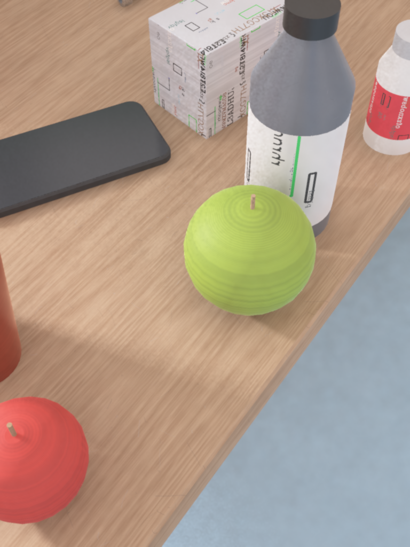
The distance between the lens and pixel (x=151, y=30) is 51.6 centimeters.
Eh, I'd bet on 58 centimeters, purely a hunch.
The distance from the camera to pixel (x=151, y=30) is 51.6 centimeters.
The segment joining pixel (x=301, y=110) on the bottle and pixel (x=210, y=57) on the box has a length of 12.6 centimeters.
